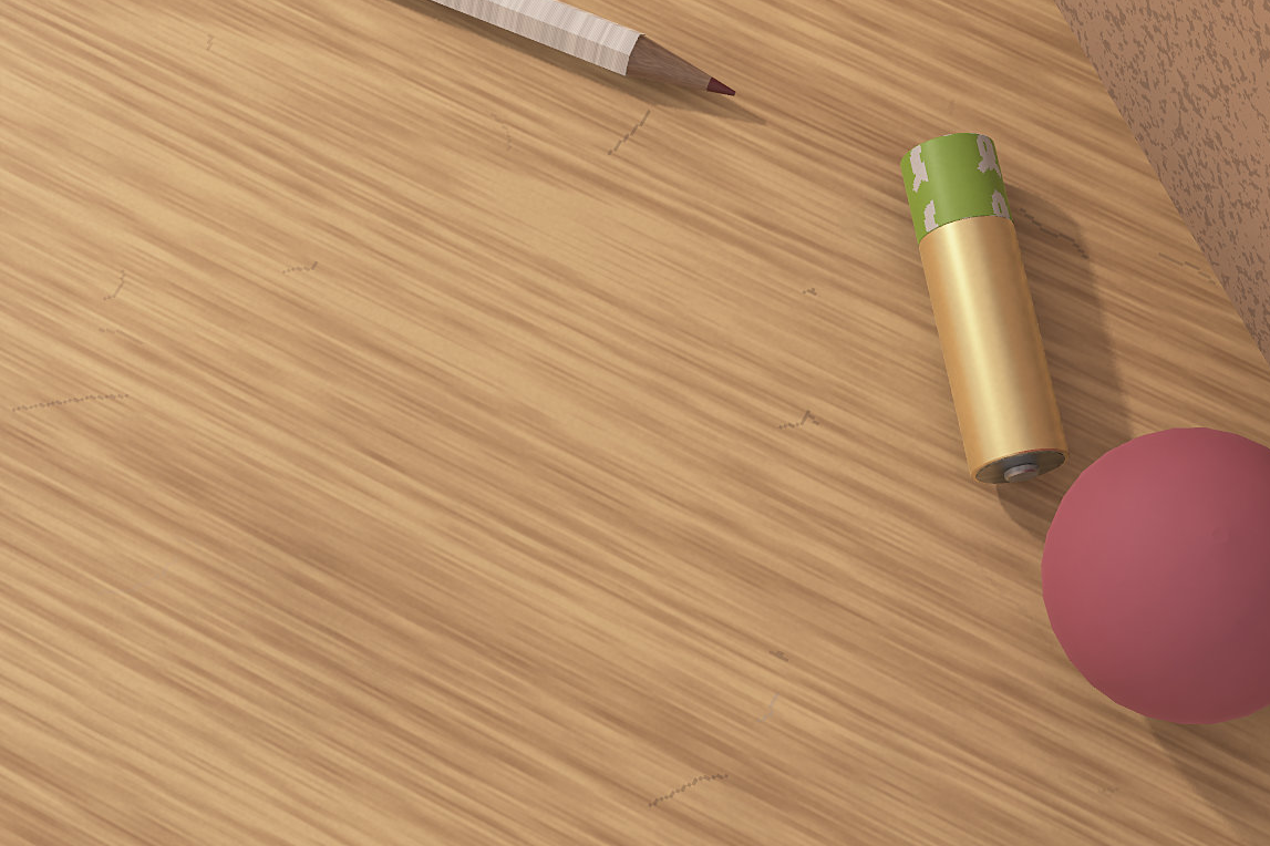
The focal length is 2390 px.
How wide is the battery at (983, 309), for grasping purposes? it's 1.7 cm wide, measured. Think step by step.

Actual size ≈ 1.7 cm (your figure)
Answer: 1.7 cm
